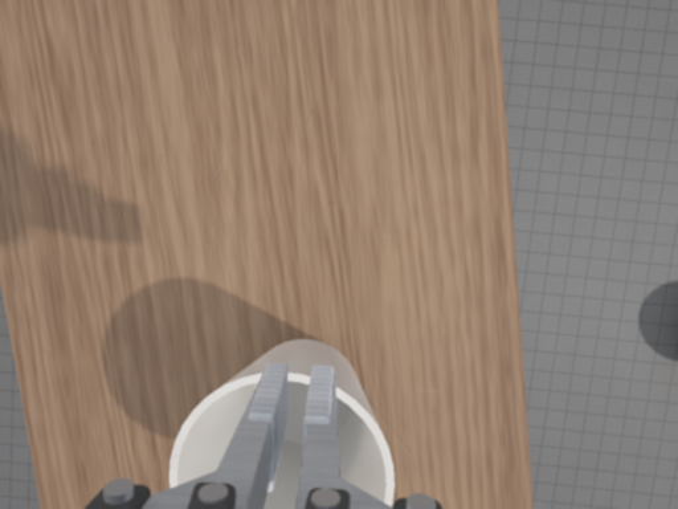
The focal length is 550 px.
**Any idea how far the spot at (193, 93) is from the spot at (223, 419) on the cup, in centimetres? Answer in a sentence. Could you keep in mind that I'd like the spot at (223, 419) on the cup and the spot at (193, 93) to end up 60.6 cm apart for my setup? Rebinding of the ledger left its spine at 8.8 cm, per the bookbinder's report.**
My estimate is 16.3 centimetres.

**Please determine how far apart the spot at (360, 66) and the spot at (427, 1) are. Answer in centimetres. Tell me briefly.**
About 4.5 centimetres apart.

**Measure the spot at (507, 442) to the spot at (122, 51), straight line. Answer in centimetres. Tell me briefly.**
Around 28.9 centimetres.

